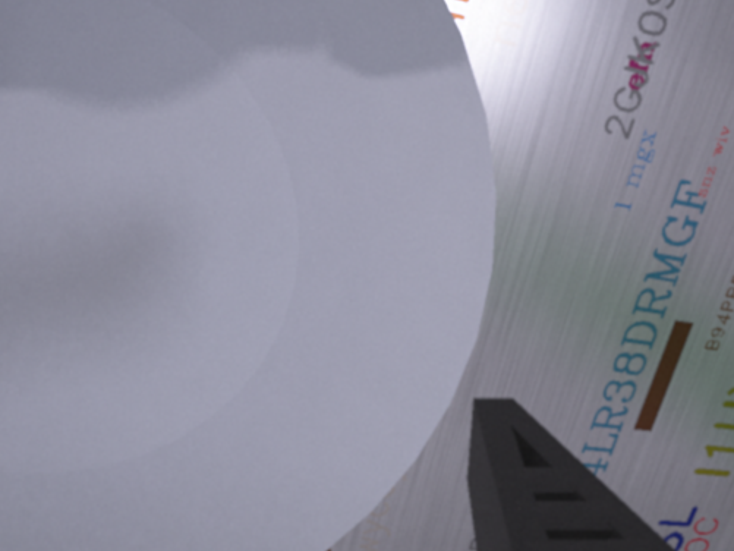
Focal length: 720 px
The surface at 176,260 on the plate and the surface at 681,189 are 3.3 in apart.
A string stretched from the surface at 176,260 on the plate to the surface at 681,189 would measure 3.3 in.
